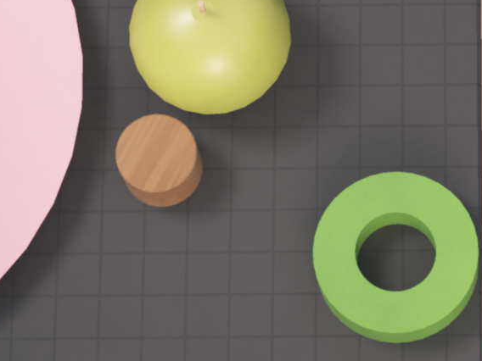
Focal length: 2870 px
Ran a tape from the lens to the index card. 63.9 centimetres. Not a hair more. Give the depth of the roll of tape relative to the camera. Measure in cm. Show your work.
Real size ≈ 6.5 cm
Edge pixels: (313, 257), (478, 257)
Size in the image = 478 − 313 = 165 px
Distance from the camera = focal length × real size / size in the image = 2870 × 6.5 / 165 = 113.1 cm
